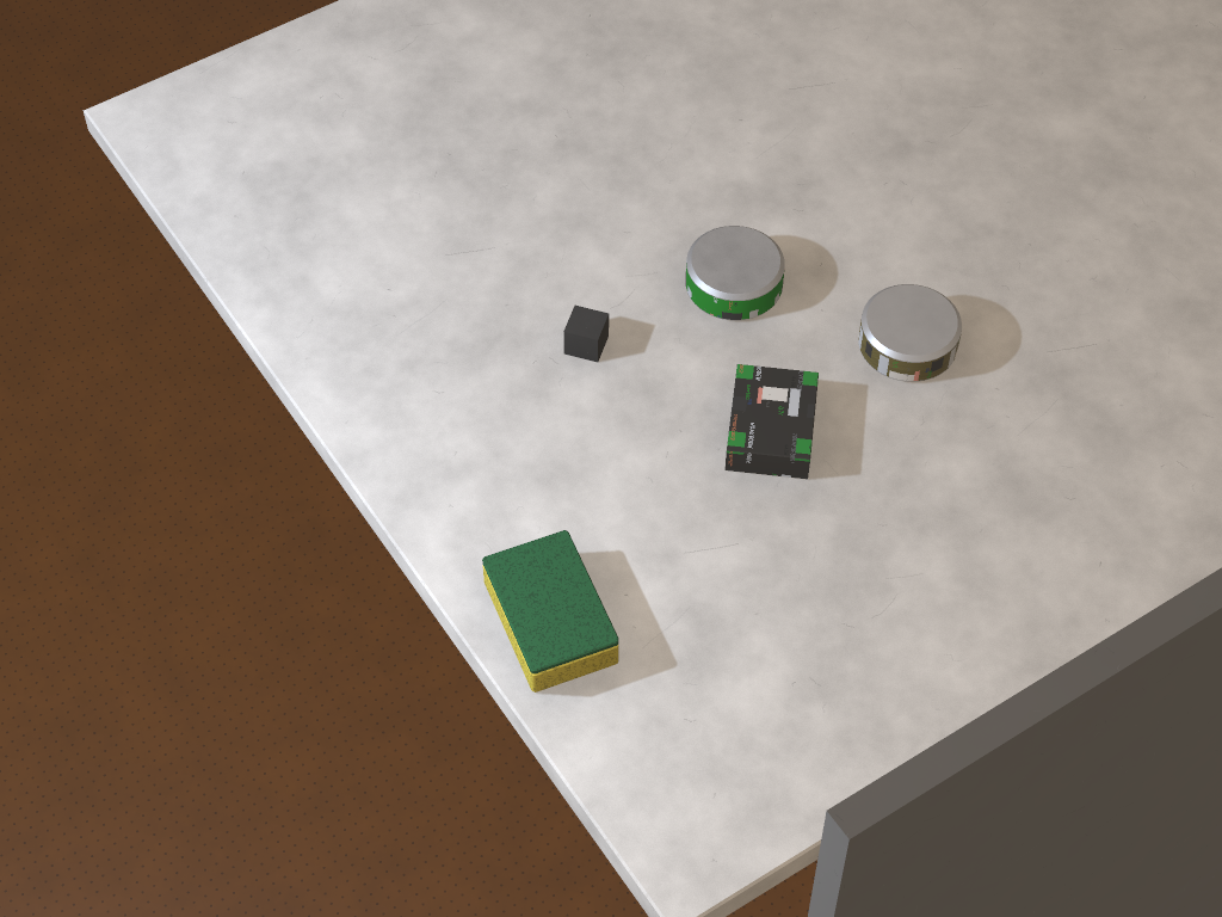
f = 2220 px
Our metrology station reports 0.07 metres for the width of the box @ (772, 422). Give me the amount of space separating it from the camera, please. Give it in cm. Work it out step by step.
Actual size ≈ 7.0 cm (given)
Edges: (731, 417), (813, 425)
Size in the image = √((813 − 731)² + (425 − 417)²) = 82 px
Depth = focal length × actual size ÷ size in the image = 2220 × 7.0 ÷ 82 = 189.5 cm
